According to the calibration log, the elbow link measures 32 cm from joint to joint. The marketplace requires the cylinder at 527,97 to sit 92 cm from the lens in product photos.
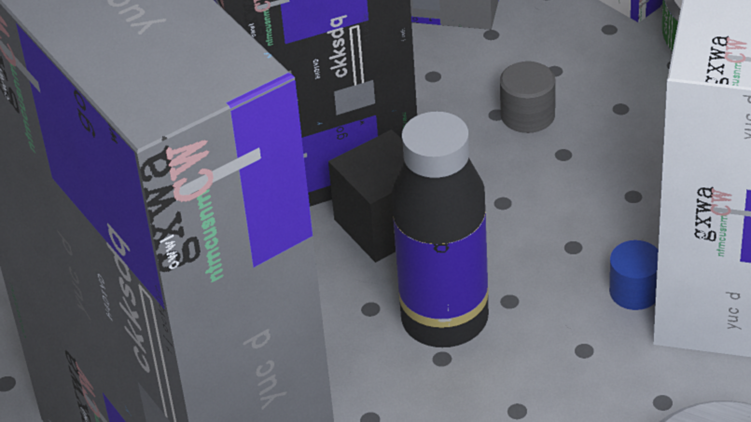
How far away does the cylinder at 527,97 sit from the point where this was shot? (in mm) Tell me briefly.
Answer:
About 1028 mm.
